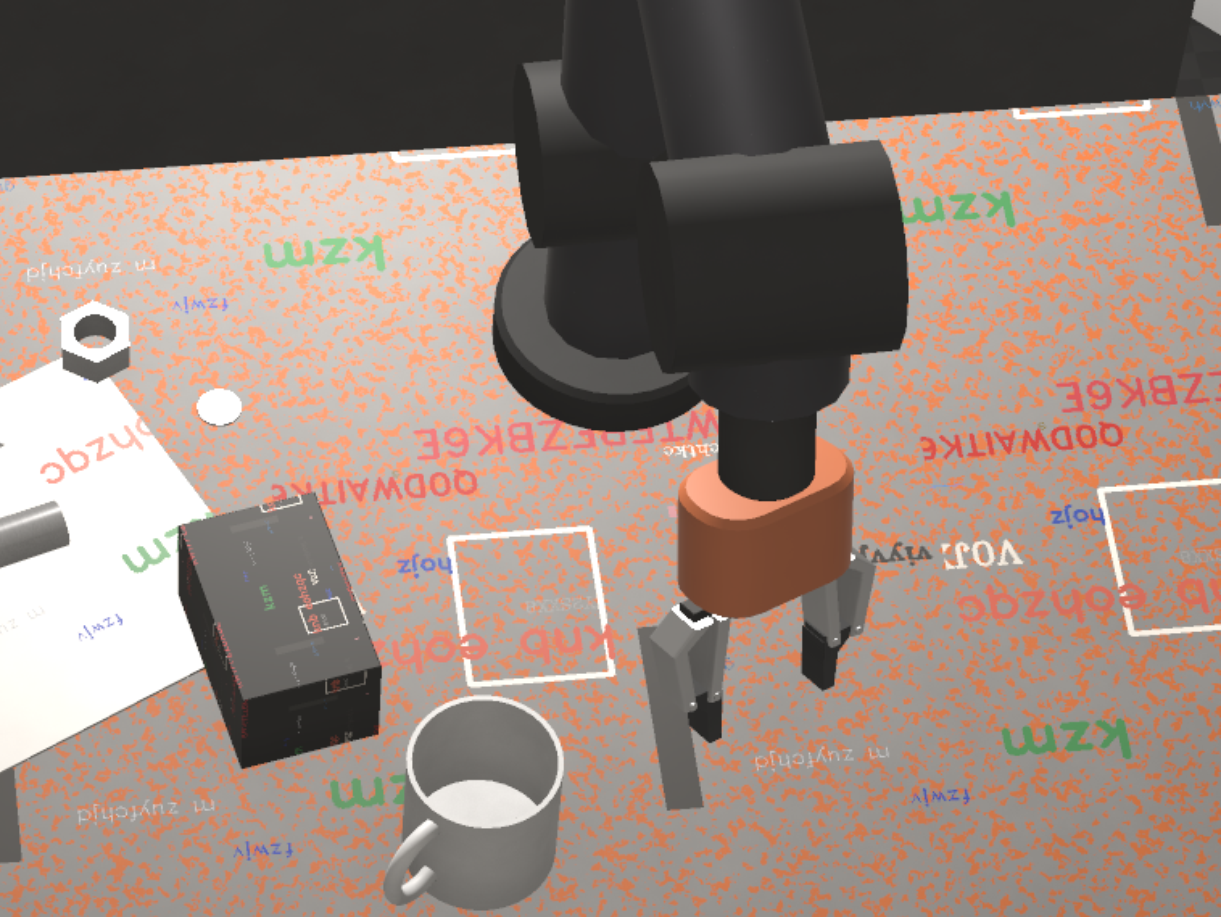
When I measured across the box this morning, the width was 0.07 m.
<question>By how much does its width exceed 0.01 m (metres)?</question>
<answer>0.06</answer>
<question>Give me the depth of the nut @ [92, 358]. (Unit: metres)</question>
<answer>2.55</answer>
